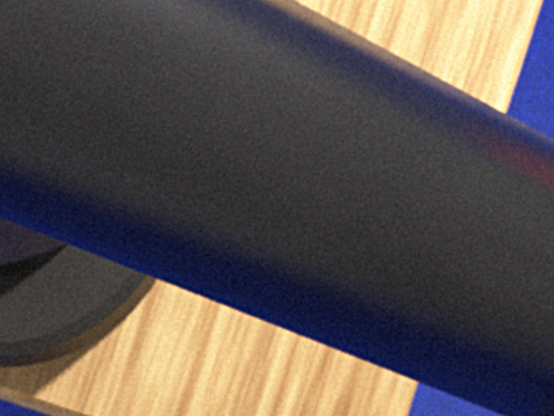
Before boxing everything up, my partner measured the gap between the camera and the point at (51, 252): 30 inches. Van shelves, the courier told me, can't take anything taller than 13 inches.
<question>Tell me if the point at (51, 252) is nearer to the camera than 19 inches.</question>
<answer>No</answer>
